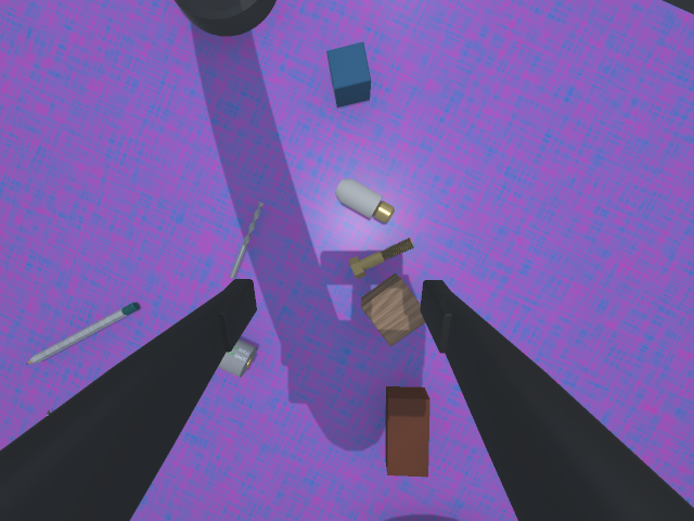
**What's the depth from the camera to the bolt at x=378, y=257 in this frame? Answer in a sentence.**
The distance between the lens and the bolt at x=378, y=257 is 214mm.

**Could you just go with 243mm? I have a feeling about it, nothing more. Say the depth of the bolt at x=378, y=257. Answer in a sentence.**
Measured from the camera, the bolt at x=378, y=257 is 214mm away.

